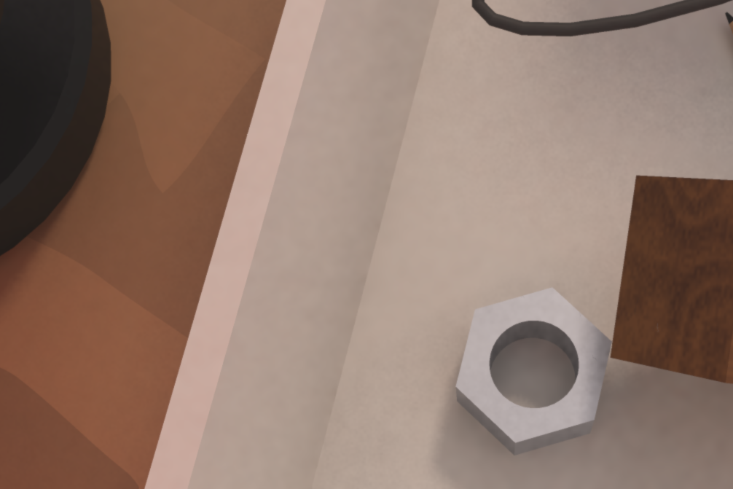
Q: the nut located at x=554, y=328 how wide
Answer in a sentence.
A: The width across the nut located at x=554, y=328 works out to 3.8 centimeters.
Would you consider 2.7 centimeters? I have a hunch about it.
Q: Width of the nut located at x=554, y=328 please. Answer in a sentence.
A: Measured across, the nut located at x=554, y=328 comes to 3.8 centimeters.
